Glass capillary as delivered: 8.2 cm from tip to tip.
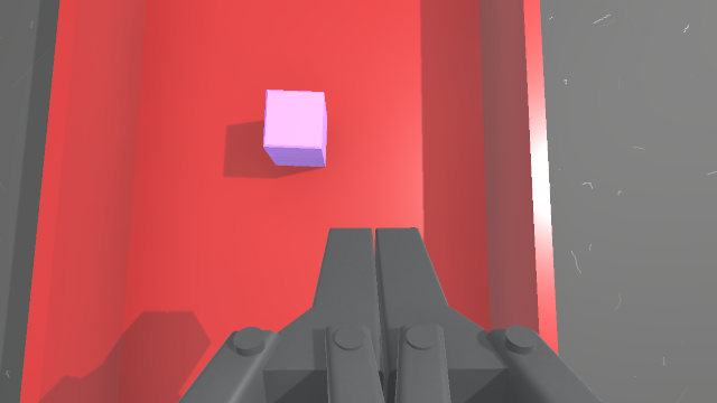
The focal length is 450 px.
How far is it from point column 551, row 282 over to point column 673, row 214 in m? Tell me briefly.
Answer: Somewhere around 0.116 m.
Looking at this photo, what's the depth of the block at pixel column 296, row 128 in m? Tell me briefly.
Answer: About 0.192 m from the camera.
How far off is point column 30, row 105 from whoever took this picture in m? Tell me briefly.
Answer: Estimated at 0.233 m.
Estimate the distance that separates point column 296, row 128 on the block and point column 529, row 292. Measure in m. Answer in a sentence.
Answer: They're about 0.115 m apart.
